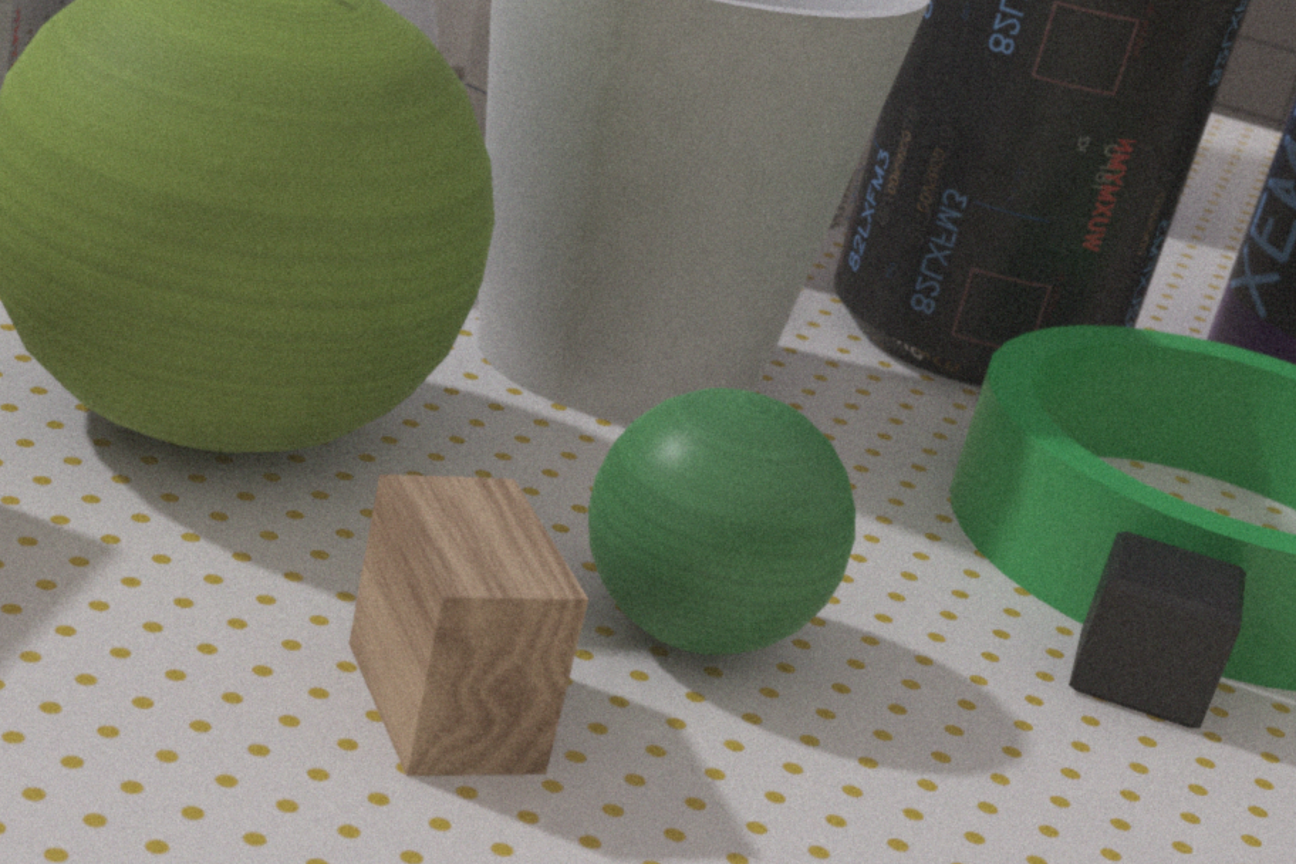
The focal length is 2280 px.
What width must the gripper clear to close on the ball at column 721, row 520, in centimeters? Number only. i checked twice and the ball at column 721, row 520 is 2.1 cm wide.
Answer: 2.1
